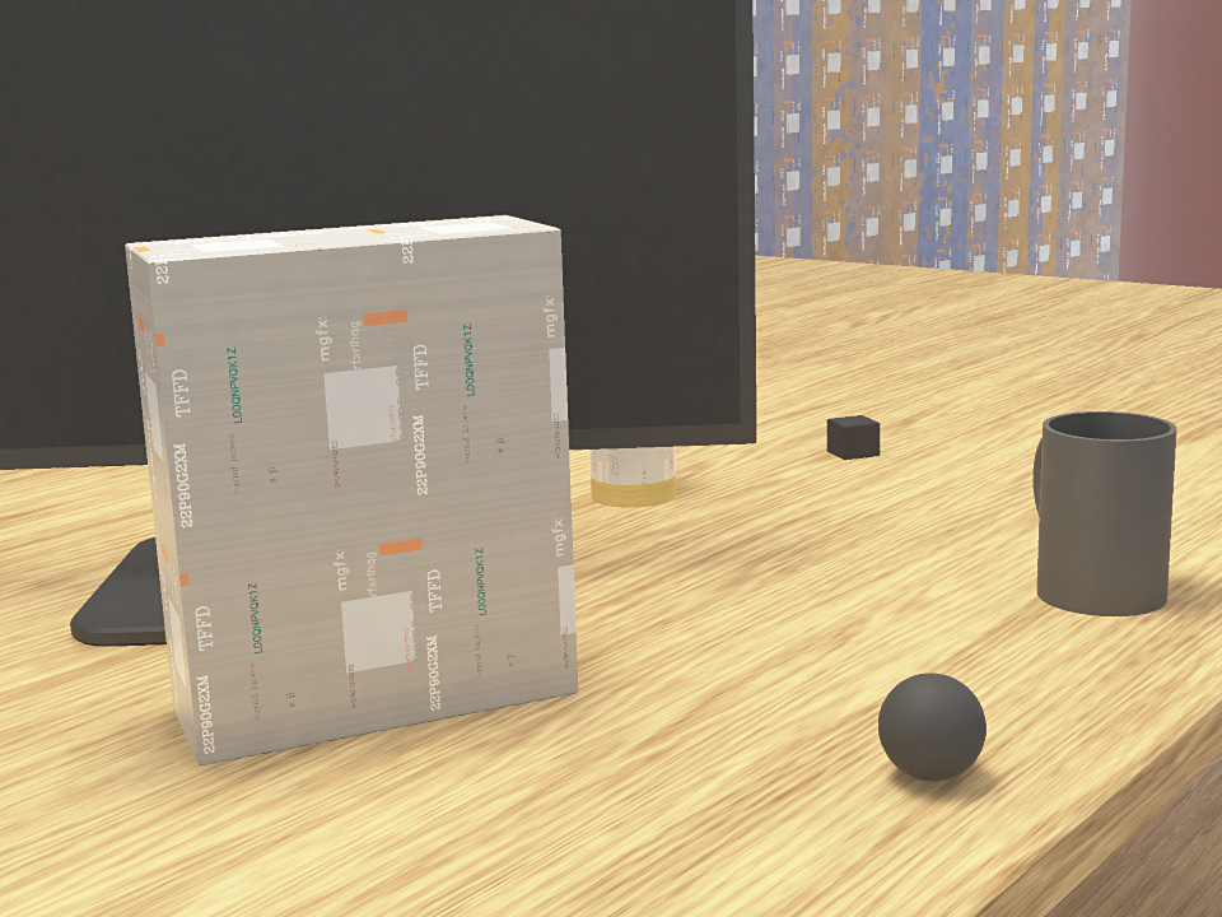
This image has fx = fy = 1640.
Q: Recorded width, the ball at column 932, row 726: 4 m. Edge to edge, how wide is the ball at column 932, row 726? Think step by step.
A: 4 m can't be right, so I'll go by the picture.
Depth ~ 64.8 cm
Opposite edges: (878, 726), (985, 726)
Size in pixels = 985 - 878 = 107 px
Actual size = depth * size in pixels / focal length = 64.8 * 107 / 1640 = 4.2 cm
